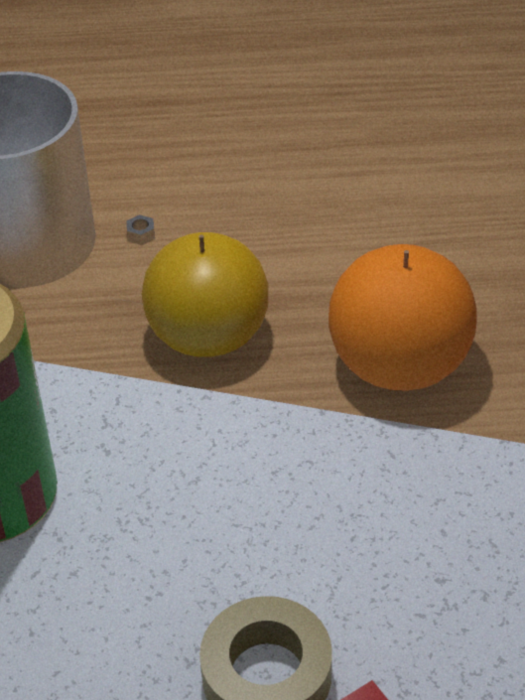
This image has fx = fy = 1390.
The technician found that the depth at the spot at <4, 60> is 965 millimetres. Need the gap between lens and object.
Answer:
965 millimetres
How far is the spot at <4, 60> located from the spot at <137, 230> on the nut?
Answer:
220 millimetres
